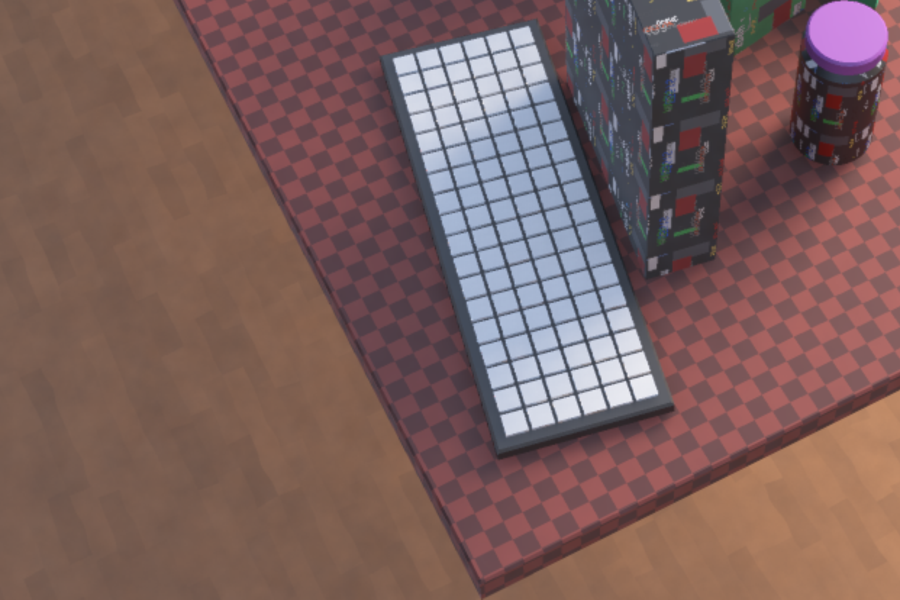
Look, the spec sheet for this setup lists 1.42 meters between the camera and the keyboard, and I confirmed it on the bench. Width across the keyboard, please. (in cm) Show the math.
Depth ≈ 142.0 cm, as given
Edges: (439, 259), (605, 210)
Span in the image = √((605 - 439)² + (259 - 210)²) = 173 px
Focal length ≈ 2060 px
True span = depth · span in the image / focal length = 142.0 · 173 / 2060 = 11.9 cm
